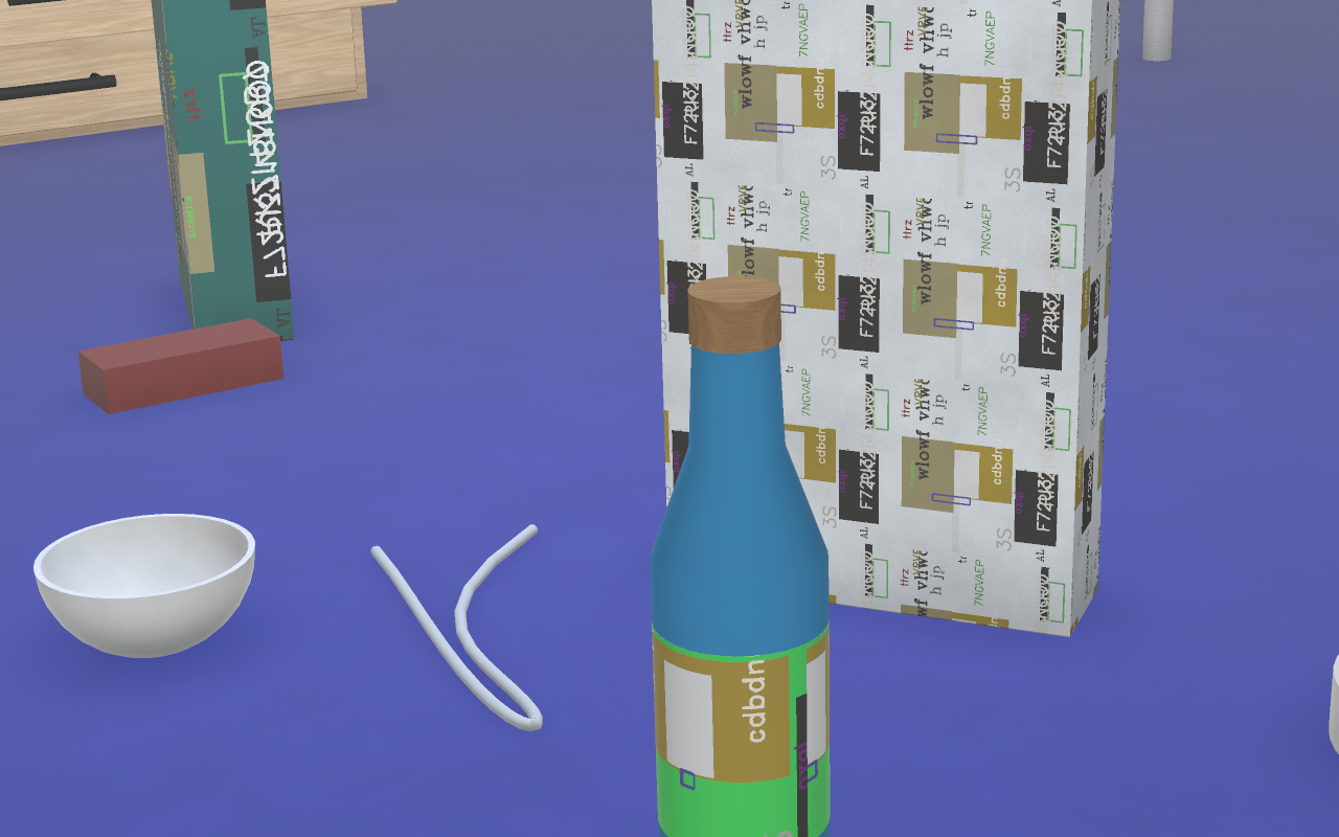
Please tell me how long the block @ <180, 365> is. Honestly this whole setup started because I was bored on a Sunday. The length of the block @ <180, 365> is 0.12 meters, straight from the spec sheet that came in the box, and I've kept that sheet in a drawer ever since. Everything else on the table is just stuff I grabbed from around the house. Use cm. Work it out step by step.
Actual size = 12.0 cm, as given
There's nothing to calculate: the length is 12.0 cm.
